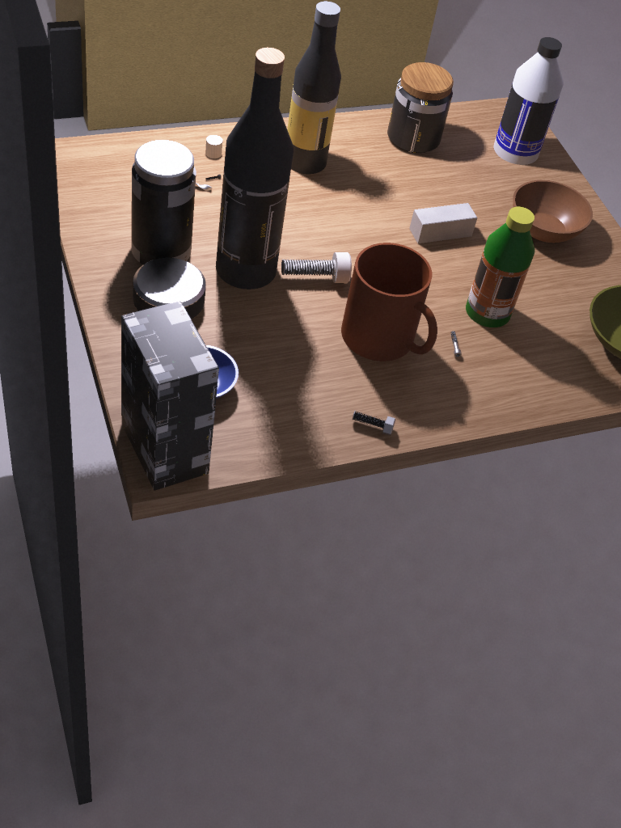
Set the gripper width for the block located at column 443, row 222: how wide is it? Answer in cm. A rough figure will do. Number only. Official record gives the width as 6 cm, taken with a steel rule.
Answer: 6
